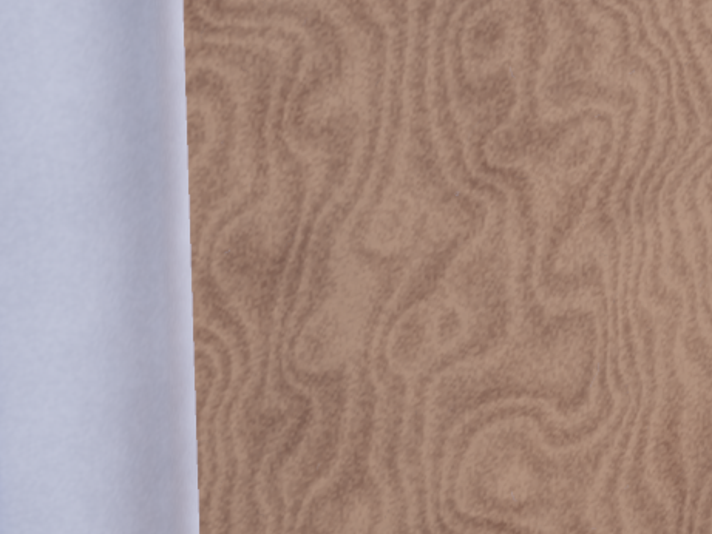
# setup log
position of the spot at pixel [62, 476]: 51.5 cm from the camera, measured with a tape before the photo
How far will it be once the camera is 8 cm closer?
43.5 cm.
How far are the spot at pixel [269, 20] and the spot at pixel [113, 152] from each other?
13.4 cm.
